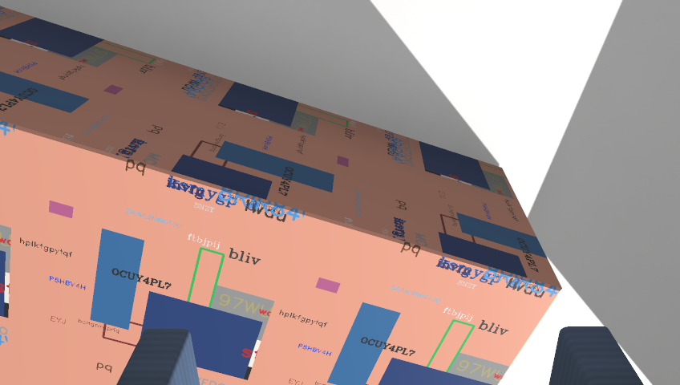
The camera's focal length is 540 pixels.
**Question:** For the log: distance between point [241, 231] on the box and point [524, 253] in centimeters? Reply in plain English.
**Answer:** The direct distance between point [241, 231] on the box and point [524, 253] works out to 9.5 cm.

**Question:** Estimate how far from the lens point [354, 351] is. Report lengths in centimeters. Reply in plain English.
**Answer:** Seen from the camera, point [354, 351] lies at a depth of 18.8 cm.

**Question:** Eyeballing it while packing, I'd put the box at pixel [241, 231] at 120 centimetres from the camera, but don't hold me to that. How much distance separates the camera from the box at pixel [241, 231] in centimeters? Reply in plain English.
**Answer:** The camera sees the box at pixel [241, 231] at a depth of 16.6 cm.

